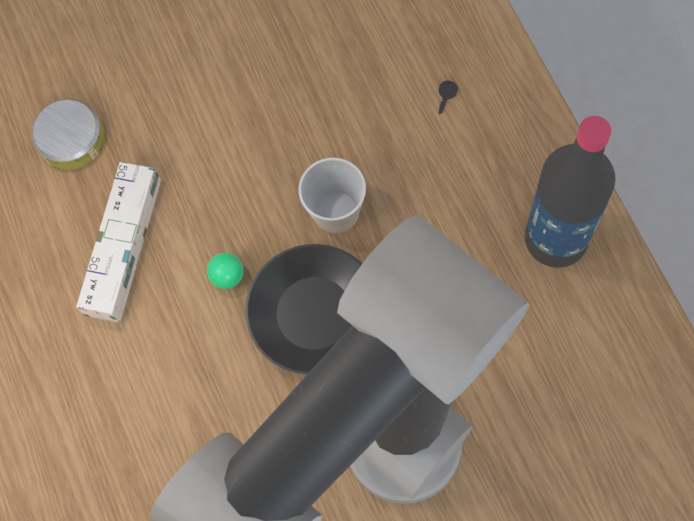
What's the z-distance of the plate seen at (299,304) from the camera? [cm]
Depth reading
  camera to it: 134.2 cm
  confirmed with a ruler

134.2 cm

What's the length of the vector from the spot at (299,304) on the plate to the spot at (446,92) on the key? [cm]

About 32.6 cm

